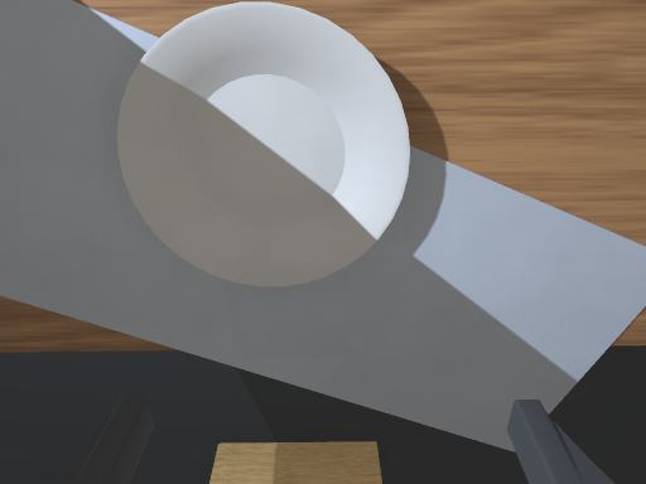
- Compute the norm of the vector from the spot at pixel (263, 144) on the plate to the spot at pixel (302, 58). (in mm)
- About 58 mm
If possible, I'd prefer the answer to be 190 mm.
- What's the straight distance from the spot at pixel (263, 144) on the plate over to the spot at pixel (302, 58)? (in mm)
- About 58 mm
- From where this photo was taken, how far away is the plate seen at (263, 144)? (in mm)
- About 291 mm
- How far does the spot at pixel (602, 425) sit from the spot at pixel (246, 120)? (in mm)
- About 1957 mm
